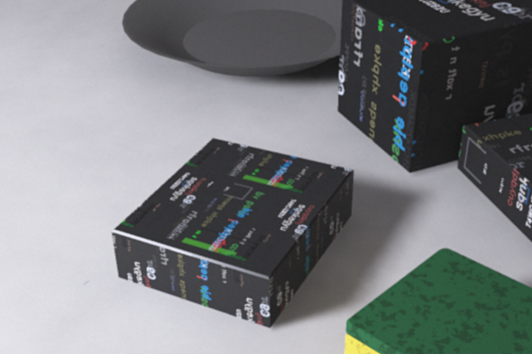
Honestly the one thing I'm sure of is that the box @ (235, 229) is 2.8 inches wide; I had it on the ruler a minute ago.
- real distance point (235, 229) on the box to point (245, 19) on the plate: 10.2 inches
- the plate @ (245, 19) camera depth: 20.2 inches
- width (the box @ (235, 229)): 2.8 inches
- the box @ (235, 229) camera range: 11.6 inches
